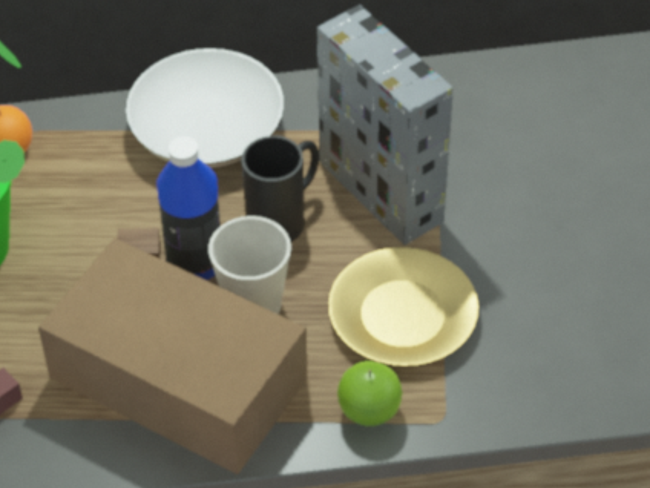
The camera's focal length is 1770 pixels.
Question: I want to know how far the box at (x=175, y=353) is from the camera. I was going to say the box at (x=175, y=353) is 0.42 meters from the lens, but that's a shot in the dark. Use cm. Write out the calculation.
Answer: Actual size ≈ 25.0 cm
Edge pixels: (65, 295), (284, 407)
Size in the image = √((284 - 65)² + (407 - 295)²) = 246 px
Distance from the camera = focal length × actual size / size in the image = 1770 × 25.0 / 246 = 179.9 cm
